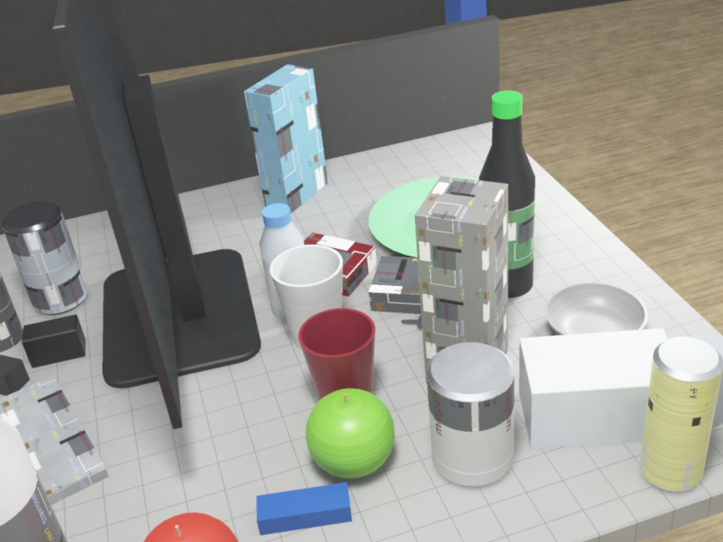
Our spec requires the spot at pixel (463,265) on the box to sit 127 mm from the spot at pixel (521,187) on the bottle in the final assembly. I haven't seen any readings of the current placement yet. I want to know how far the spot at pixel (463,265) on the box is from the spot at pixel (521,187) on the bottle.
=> approx. 169 mm
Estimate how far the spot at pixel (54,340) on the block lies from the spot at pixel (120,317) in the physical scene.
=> approx. 84 mm
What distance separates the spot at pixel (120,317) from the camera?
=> approx. 1021 mm
